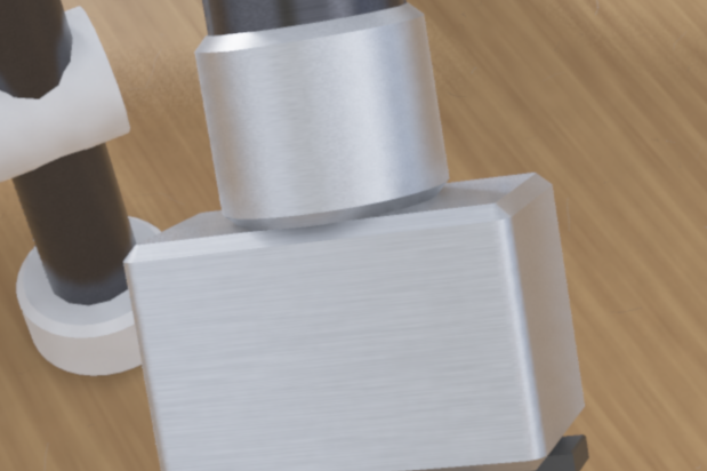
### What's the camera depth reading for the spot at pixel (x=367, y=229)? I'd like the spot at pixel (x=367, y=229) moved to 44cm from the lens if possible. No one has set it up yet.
47cm

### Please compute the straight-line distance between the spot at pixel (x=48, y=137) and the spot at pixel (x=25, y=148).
1cm

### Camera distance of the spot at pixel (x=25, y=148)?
92cm

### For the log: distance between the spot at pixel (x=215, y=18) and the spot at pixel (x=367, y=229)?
6cm

